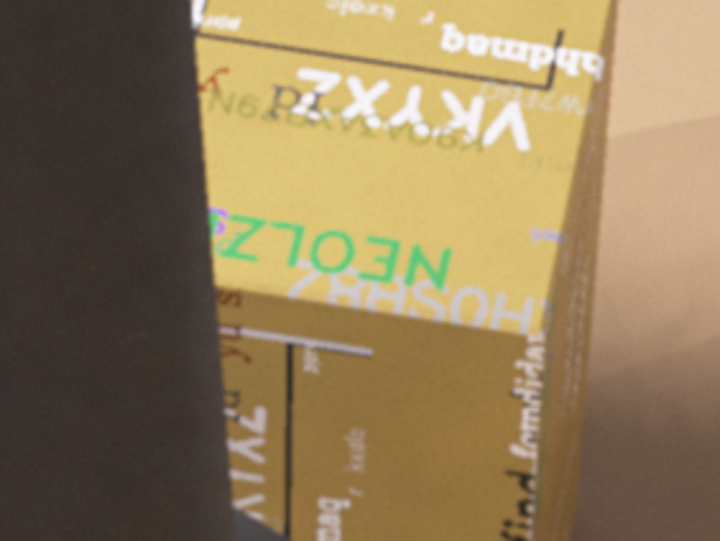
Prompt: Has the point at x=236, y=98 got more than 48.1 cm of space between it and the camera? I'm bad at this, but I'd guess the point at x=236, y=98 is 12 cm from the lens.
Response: yes

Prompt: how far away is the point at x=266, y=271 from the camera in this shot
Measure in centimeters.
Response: 67.8

